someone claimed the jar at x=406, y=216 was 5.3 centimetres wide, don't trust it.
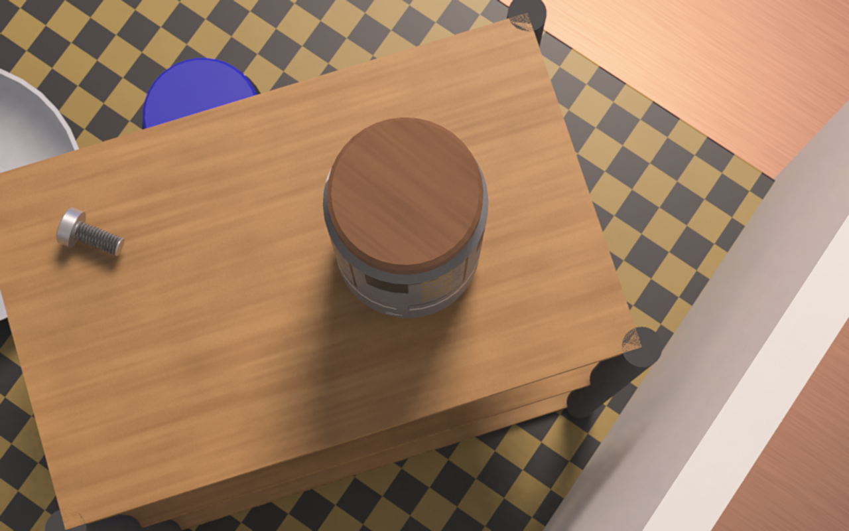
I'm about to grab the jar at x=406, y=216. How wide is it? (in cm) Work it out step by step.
Distance from the camera ≈ 66.4 cm
Opposite edges: (331, 240), (486, 193)
Apparent size = √((486 - 331)² + (240 - 193)²) = 162 px
Focal length ≈ 1560 px
Physical size = distance from the camera · apparent size / focal length = 66.4 · 162 / 1560 = 6.9 cm
